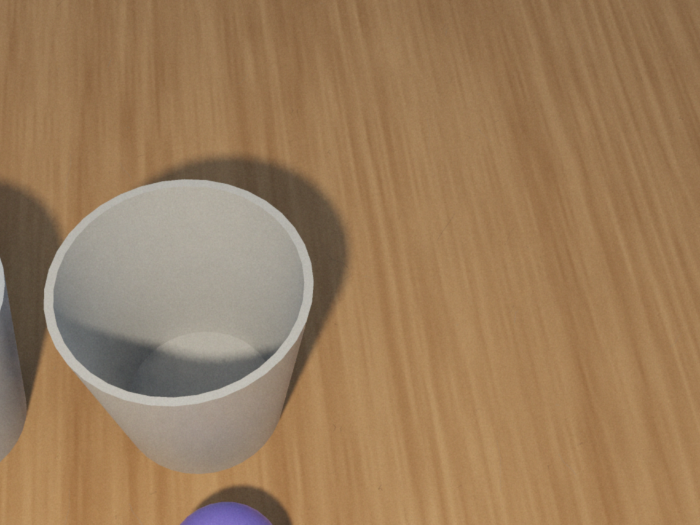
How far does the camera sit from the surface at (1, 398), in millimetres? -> Roughly 405 mm.
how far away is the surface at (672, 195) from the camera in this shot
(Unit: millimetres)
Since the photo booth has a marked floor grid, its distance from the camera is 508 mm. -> 508 mm.
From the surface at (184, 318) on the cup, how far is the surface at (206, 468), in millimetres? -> Roughly 61 mm.
